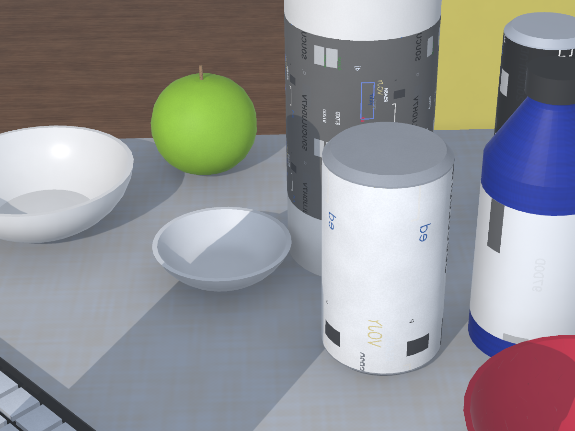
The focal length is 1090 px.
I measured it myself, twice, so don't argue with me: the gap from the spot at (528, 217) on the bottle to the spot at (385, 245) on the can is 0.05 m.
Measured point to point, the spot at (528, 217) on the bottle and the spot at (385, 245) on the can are 0.05 m apart.
